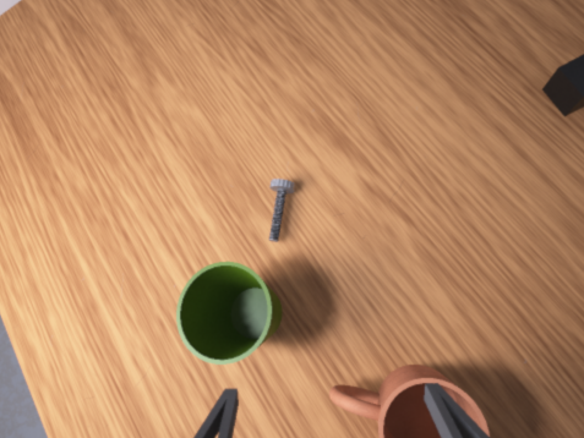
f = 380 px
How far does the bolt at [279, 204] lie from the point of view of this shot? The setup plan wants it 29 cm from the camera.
~36.4 cm
